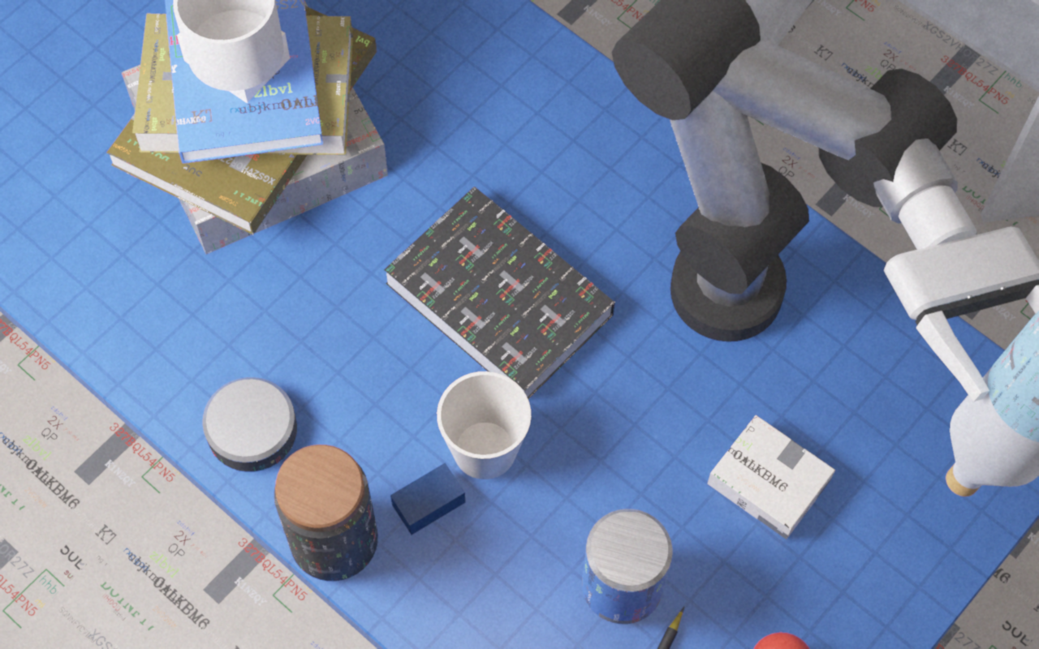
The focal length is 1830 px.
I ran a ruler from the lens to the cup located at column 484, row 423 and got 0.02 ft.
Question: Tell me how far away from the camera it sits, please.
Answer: Roughly 5.7 ft. The 0.02 ft figure must have the wrong number or unit.

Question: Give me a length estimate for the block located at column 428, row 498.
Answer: approximately 0.2 ft

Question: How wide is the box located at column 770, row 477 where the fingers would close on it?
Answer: approximately 0.3 ft

